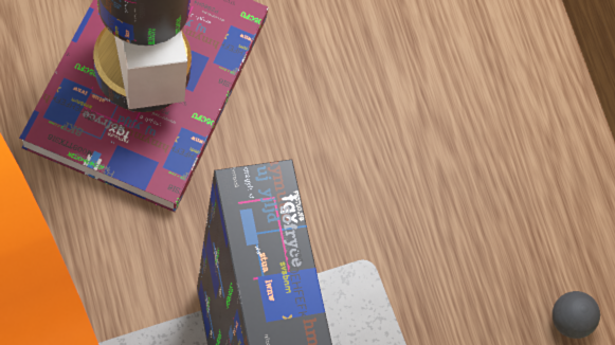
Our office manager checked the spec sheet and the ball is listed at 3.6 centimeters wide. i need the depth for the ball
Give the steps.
Physical size ≈ 3.6 cm (your figure)
Edges: (552, 314), (599, 314)
Size in the image = 599 - 552 = 47 px
Focal length ≈ 1180 px
Depth = focal length · physical size / size in the image = 1180 · 3.6 / 47 = 90.4 cm
